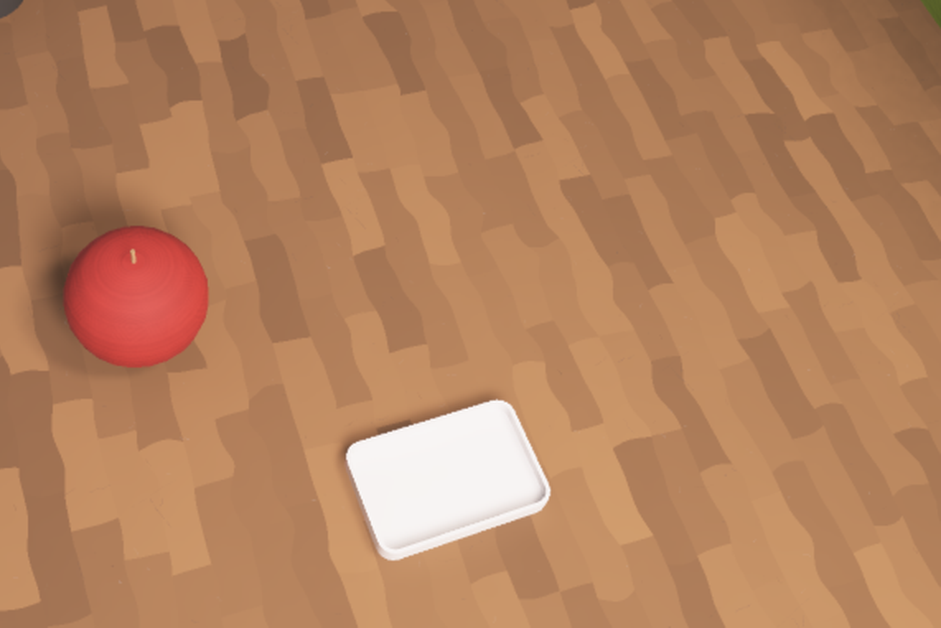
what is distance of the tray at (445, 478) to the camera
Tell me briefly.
Approximately 70.9 centimetres.
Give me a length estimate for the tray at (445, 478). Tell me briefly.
around 10.3 centimetres
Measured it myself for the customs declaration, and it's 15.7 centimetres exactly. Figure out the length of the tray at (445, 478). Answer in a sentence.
It's 15.7 centimetres.
